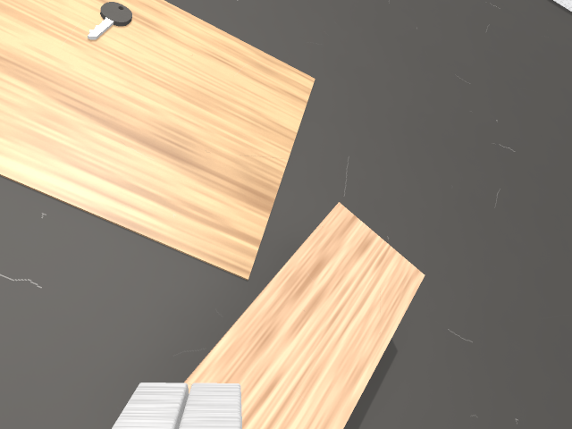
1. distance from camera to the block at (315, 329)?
21.3 cm.
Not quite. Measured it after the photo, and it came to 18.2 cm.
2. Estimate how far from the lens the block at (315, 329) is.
18.2 cm.
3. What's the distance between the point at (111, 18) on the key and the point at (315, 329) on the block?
23.2 cm.
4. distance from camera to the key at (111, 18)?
28.6 cm.
